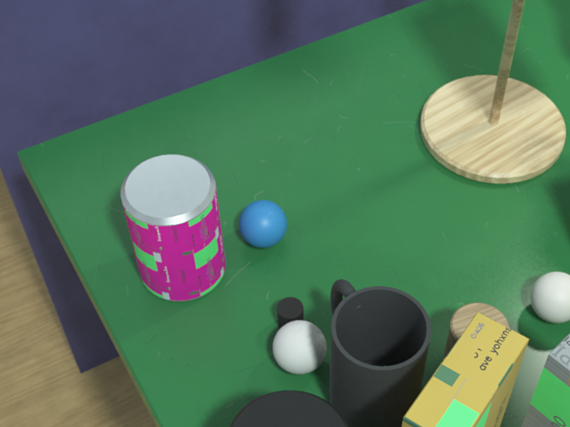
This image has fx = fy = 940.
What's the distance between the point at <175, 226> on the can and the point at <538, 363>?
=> From the point at <175, 226> on the can to the point at <538, 363> it is 31.3 cm.
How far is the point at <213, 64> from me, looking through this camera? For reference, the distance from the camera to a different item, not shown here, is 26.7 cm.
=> The point at <213, 64> has a depth from the camera of 117.5 cm.
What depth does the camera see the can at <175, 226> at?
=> The z-distance from the camera to the can at <175, 226> is 72.1 cm.
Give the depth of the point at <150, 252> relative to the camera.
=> Measured from the camera, the point at <150, 252> is 75 cm away.
